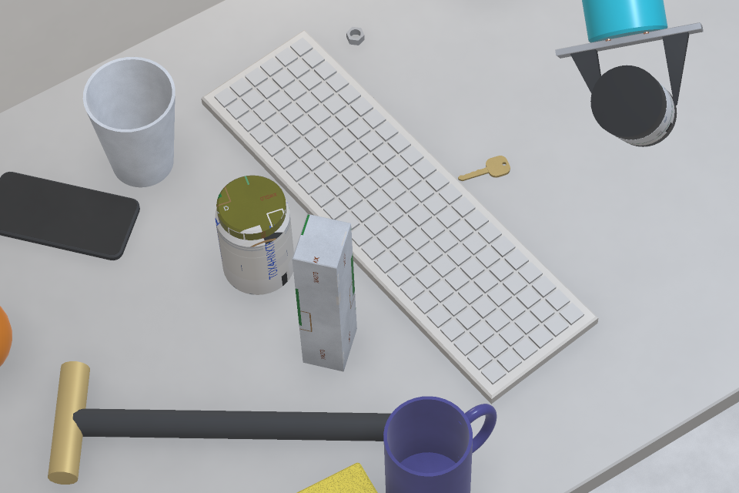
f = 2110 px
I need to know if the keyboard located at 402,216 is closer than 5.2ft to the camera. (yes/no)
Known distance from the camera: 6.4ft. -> no
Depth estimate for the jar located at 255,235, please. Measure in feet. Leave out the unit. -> 6
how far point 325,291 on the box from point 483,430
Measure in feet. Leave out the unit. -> 0.6
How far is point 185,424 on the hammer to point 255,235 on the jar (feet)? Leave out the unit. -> 0.6
